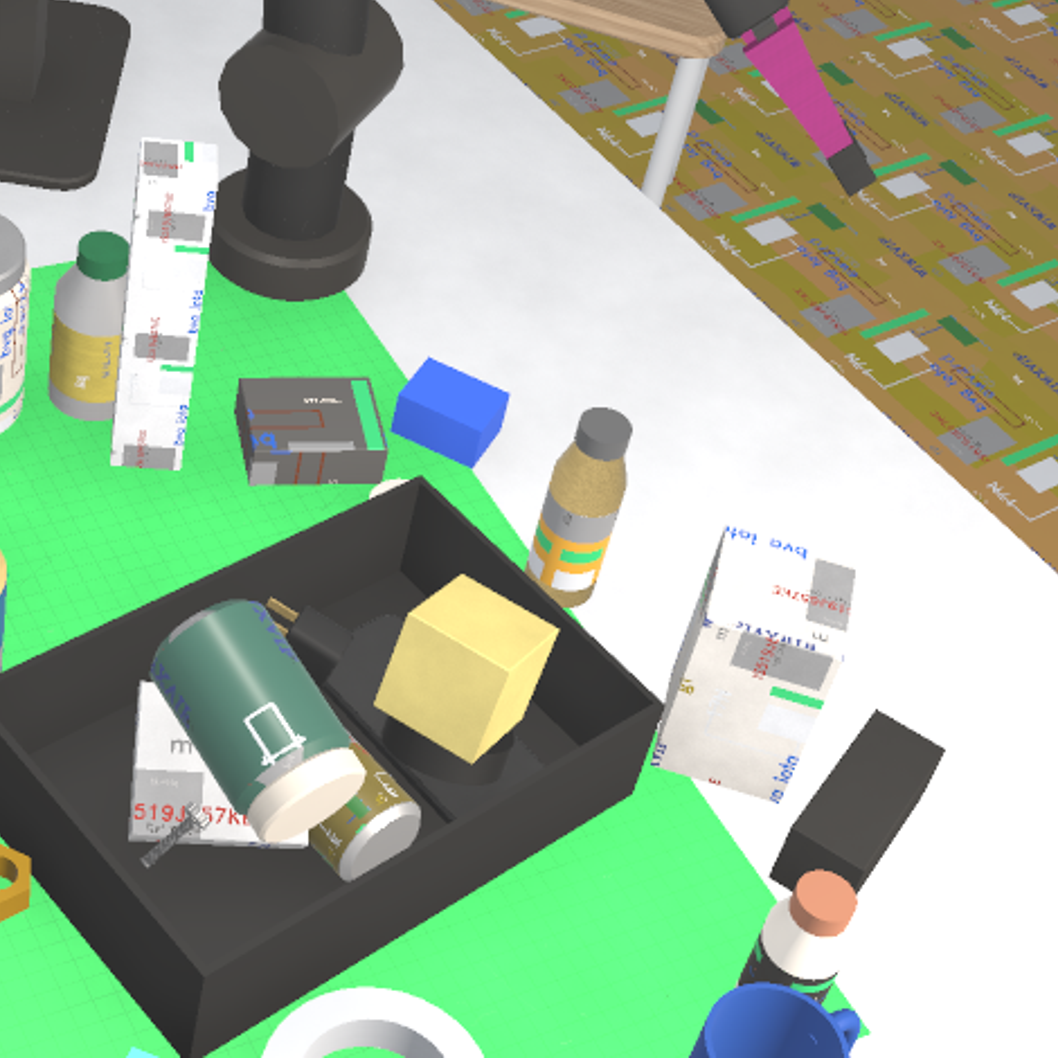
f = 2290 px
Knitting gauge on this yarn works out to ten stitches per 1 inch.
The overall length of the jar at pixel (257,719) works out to 5 inches.
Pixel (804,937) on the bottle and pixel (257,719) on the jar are 11 inches apart.
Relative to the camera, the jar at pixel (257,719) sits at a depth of 43 inches.
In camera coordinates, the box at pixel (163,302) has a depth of 50 inches.
